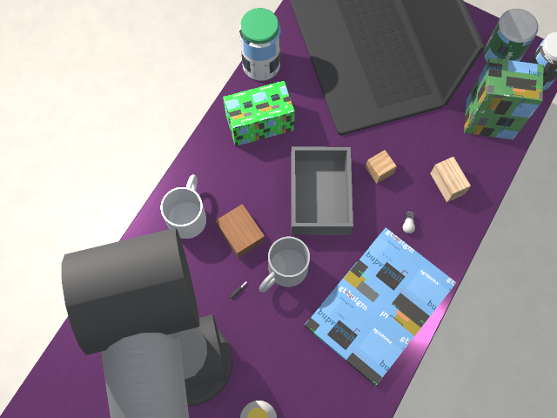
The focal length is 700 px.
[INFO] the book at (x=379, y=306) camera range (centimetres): 123
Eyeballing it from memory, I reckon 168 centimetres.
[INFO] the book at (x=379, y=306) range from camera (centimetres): 123
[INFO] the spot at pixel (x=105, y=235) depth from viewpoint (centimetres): 228
